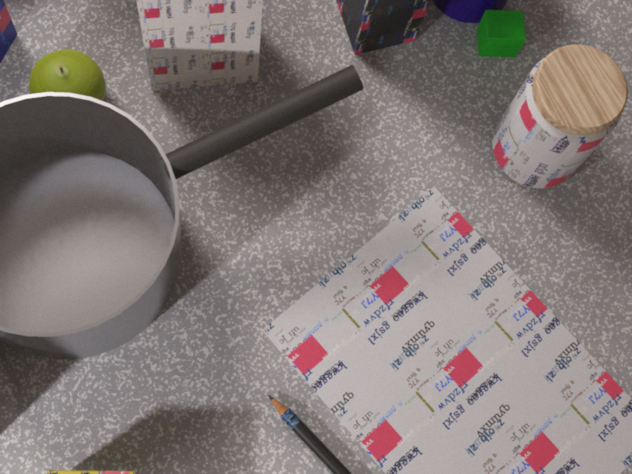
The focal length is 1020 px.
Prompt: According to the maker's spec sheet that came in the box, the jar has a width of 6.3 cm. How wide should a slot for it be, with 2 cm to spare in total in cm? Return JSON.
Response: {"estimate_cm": 8.3}

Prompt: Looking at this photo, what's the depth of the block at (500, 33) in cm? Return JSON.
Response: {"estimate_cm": 73.2}

